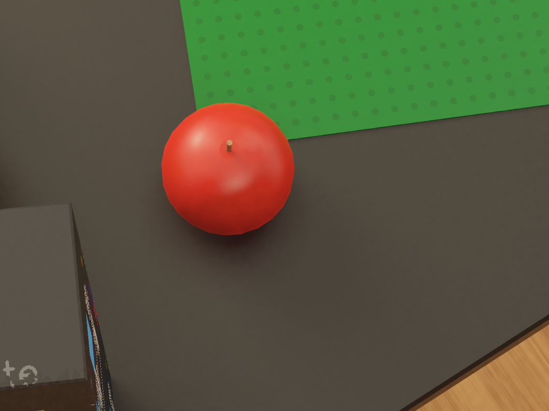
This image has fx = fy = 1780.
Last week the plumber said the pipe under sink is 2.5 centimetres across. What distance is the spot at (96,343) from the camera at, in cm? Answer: 65.8 centimetres
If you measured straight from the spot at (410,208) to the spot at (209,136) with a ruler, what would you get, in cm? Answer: 11.3 centimetres
